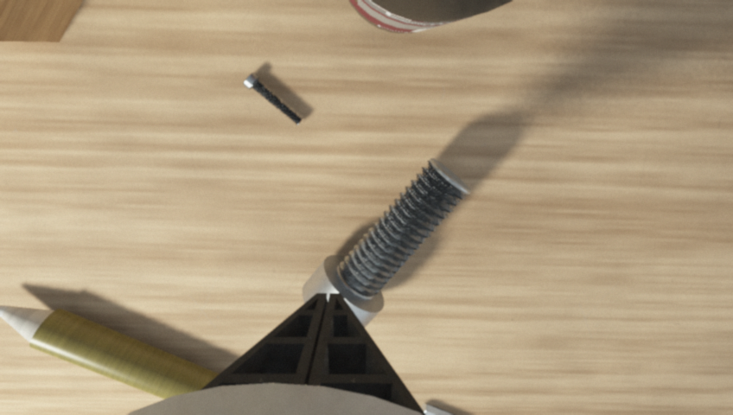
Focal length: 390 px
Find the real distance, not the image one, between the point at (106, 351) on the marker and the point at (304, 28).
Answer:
0.161 m
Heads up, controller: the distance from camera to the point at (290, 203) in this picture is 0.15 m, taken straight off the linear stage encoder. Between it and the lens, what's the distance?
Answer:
0.15 m
